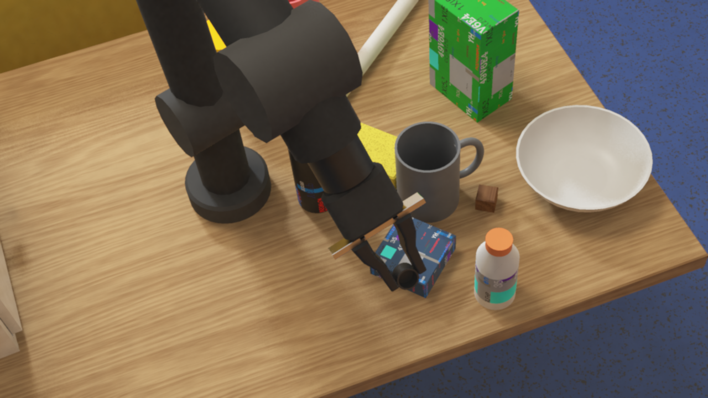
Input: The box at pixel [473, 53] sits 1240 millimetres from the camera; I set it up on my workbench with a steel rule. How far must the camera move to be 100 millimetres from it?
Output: 1140 millimetres
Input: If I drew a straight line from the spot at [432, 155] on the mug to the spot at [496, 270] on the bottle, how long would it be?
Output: approximately 215 millimetres
